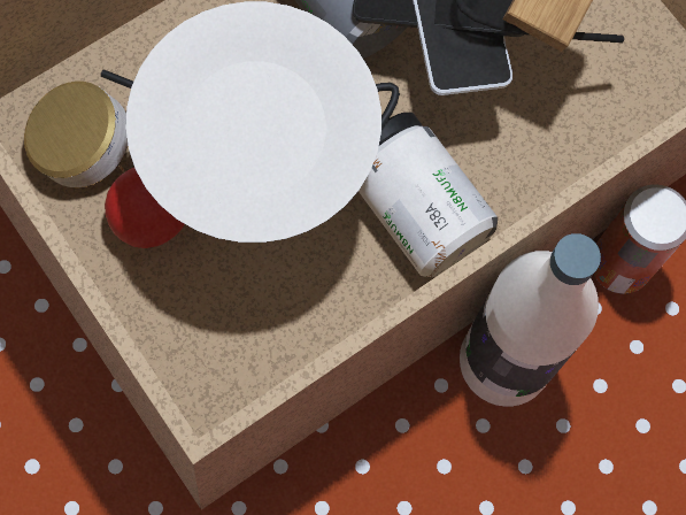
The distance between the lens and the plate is 4 feet.
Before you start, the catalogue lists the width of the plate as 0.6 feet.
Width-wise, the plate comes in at 0.6 feet.
